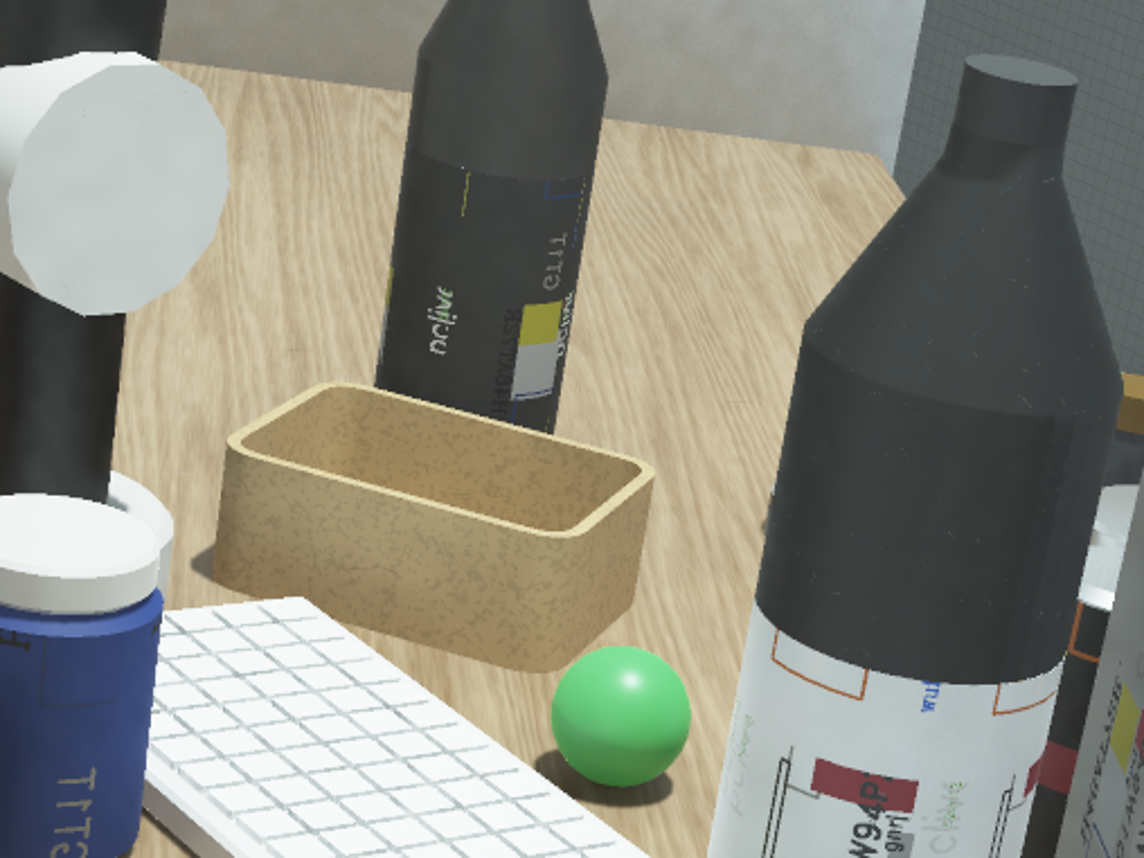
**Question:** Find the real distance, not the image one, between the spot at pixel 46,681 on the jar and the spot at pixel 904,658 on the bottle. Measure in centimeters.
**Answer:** 27.6

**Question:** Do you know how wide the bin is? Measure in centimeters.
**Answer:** 16.4

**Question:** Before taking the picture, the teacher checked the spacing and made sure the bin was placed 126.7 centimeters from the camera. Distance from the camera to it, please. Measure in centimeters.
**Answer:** 126.7

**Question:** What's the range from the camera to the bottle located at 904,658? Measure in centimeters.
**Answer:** 91.1

